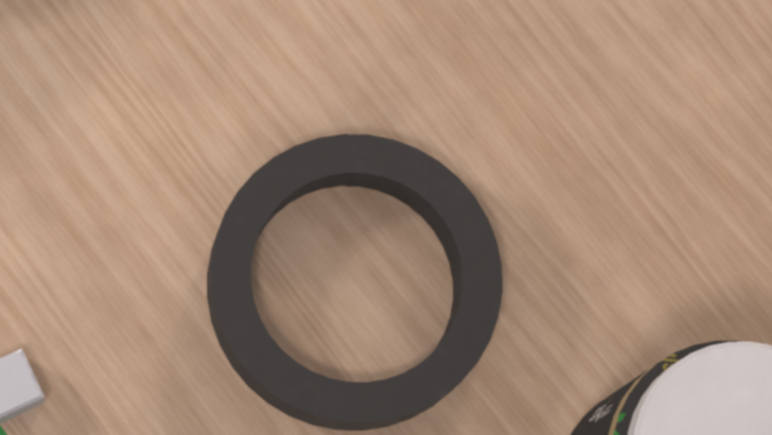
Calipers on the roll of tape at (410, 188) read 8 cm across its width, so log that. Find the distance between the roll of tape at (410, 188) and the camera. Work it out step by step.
Real span ≈ 8.0 cm (as stated)
Edge pixels: (217, 231), (491, 334)
Span in the image = √((491 - 217)² + (334 - 231)²) = 293 px
Focal length ≈ 2860 px
Depth = focal length · real span / span in the image = 2860 · 8.0 / 293 = 78.1 cm
